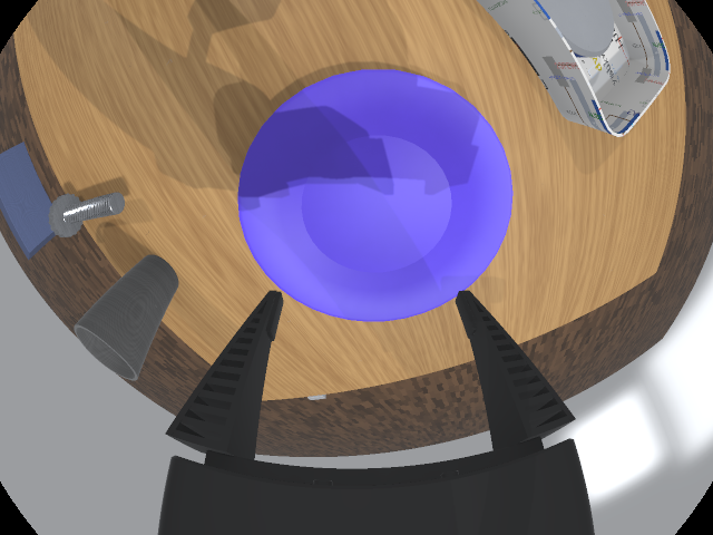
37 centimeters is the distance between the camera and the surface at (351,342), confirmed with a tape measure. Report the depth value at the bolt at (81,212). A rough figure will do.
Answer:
About 18 centimeters.
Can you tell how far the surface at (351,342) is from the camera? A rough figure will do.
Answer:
37 centimeters.
